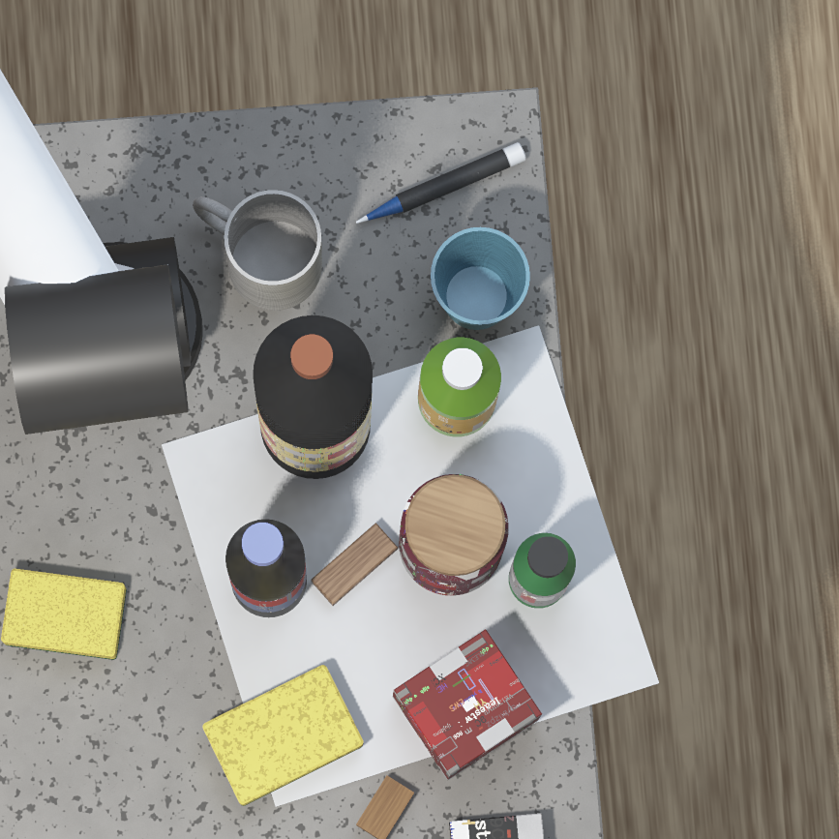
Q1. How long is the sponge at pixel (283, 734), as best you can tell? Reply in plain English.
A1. Approximately 0.11 m.

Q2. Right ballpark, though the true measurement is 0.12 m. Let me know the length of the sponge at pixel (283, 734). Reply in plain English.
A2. 0.12 m.

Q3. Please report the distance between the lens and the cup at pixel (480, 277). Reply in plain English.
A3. It's 3.26 m away.

